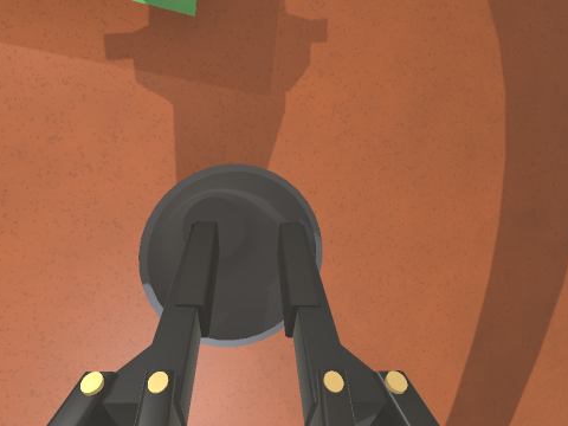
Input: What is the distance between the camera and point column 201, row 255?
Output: 9.8 cm
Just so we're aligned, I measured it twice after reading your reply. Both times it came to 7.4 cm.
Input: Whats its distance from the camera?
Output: 7.4 cm
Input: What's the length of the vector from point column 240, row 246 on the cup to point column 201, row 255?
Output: 8.4 cm
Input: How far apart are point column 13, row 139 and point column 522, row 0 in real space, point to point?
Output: 33.3 cm
